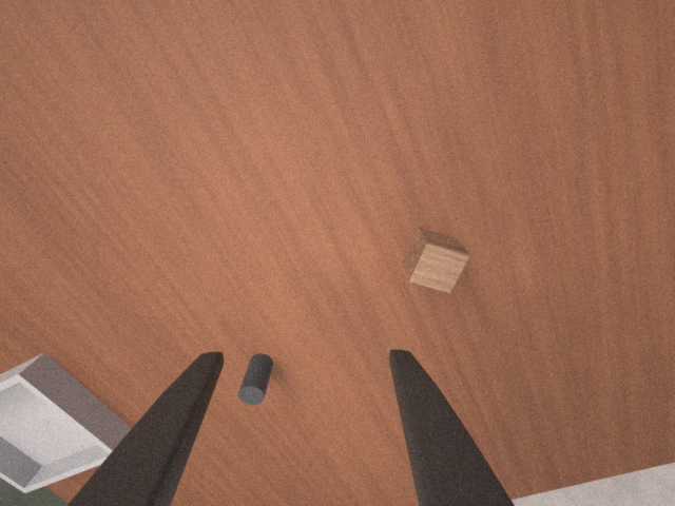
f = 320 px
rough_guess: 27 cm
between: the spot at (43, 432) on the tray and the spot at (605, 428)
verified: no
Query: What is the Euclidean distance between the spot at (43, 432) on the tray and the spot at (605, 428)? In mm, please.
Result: From the spot at (43, 432) on the tray to the spot at (605, 428) it is 495 mm.
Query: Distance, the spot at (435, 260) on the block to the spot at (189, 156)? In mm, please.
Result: Measured in 3D, the distance from the spot at (435, 260) on the block to the spot at (189, 156) is 154 mm.
